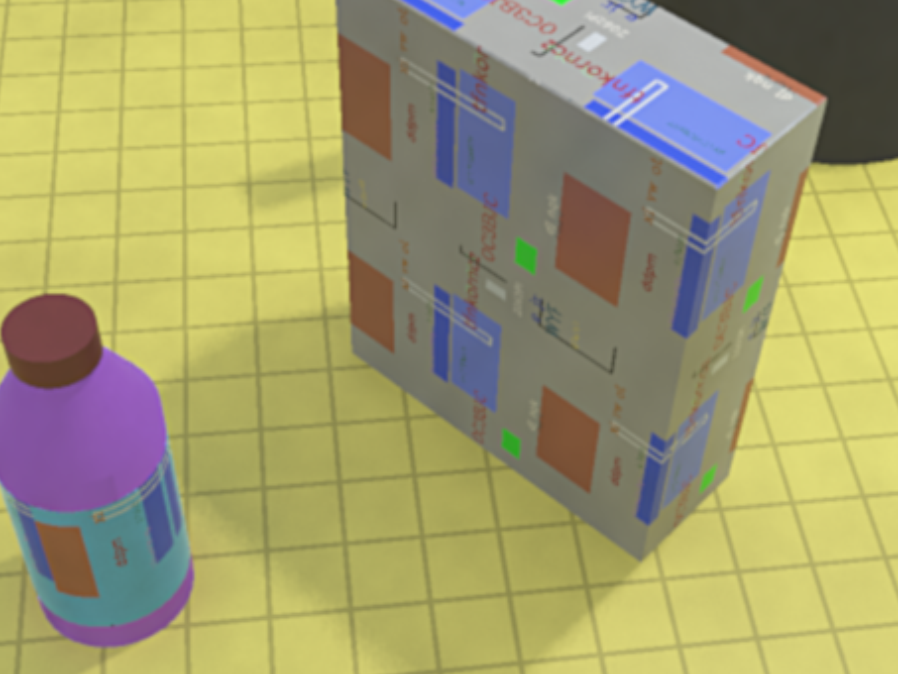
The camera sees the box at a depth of 51.9 cm.
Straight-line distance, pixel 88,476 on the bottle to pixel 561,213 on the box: 18.1 cm.
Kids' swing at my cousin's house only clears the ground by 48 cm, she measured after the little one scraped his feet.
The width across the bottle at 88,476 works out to 5.7 cm.
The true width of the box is 18 cm.
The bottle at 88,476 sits 49.9 cm from the camera.
